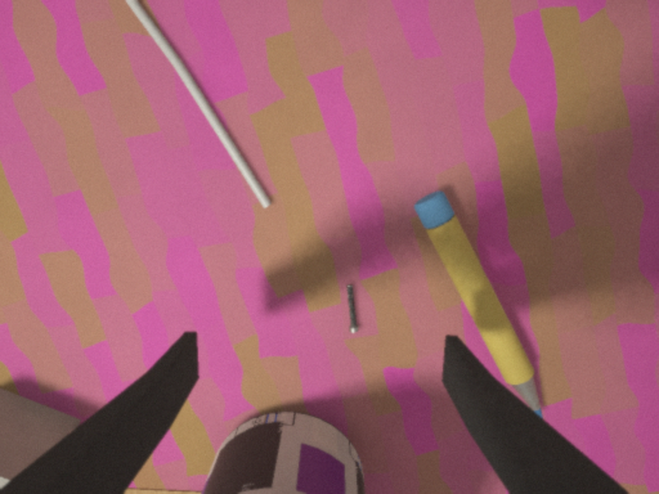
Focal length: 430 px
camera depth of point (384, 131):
18.2 cm
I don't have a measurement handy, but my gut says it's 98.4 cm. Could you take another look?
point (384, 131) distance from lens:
18.2 cm
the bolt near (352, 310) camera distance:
19.5 cm
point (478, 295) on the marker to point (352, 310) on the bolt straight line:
5.5 cm
